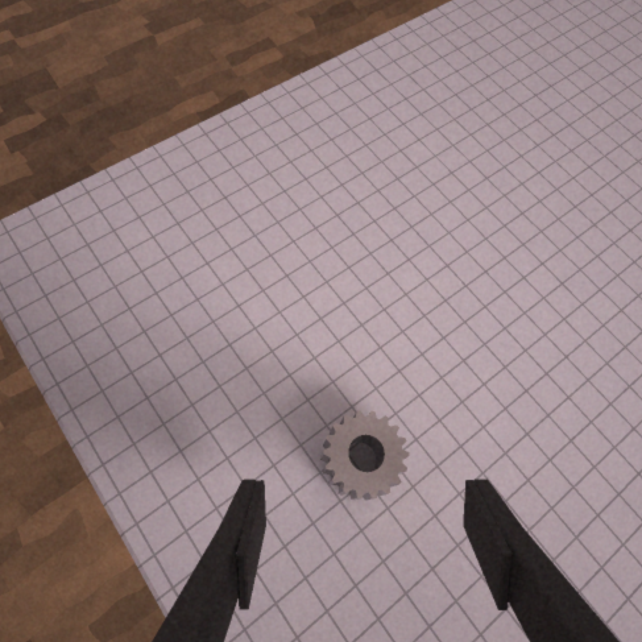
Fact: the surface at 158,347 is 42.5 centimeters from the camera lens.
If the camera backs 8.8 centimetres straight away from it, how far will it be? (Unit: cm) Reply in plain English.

It works out to 51.3 centimetres.

